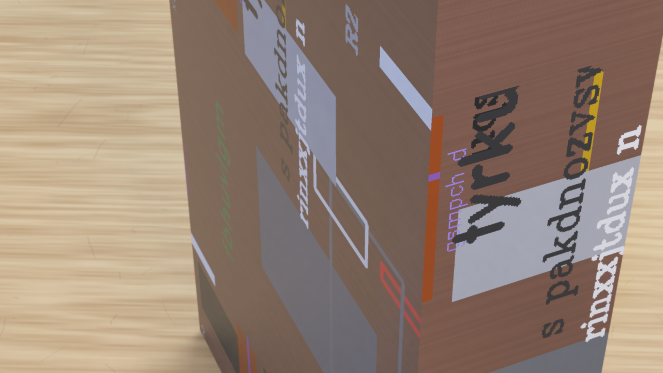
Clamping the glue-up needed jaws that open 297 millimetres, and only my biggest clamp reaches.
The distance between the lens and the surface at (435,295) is 325 millimetres.
